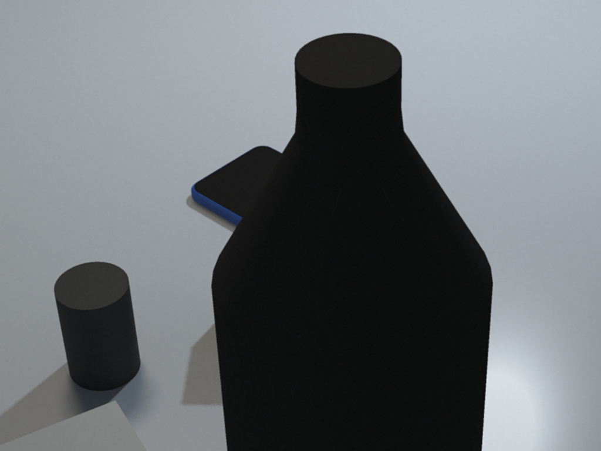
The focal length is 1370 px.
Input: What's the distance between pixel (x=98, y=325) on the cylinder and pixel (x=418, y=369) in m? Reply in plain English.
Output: The Euclidean distance from pixel (x=98, y=325) on the cylinder to pixel (x=418, y=369) measures 0.329m.
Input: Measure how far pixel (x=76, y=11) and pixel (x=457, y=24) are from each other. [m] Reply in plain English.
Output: The straight-line distance between pixel (x=76, y=11) and pixel (x=457, y=24) is 0.293m.
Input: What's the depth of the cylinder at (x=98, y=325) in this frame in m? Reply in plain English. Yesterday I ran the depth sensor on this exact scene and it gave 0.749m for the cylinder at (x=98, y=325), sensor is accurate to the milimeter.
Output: Seen from the camera, the cylinder at (x=98, y=325) lies at a depth of 0.749m.
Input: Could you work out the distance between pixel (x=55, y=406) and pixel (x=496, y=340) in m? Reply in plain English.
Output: The vector from pixel (x=55, y=406) to pixel (x=496, y=340) has a length of 0.257m.
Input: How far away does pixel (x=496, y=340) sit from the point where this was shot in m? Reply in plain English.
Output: The distance between the lens and pixel (x=496, y=340) is 0.801m.
